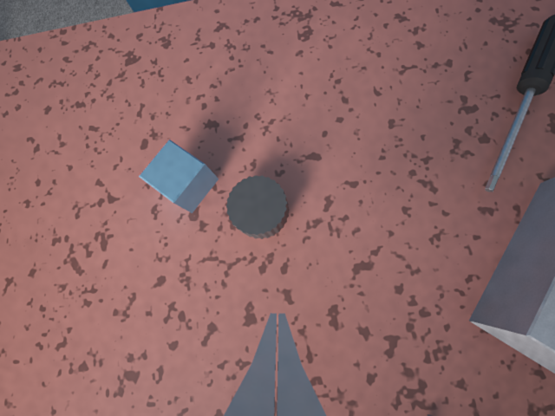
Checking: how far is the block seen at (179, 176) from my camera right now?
187mm
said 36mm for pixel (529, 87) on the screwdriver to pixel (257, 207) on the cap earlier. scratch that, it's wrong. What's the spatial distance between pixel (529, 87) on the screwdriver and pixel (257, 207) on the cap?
197mm
